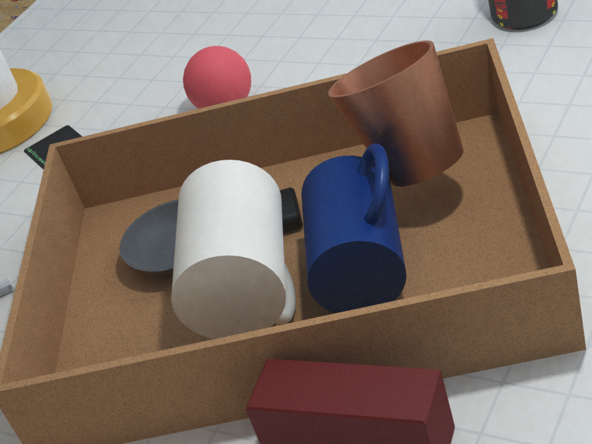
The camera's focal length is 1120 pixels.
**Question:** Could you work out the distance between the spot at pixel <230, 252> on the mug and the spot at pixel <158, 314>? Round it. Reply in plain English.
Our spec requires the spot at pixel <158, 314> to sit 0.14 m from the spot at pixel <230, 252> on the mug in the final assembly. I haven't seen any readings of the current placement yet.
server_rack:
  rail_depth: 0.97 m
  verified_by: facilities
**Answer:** Estimated: 0.16 m.

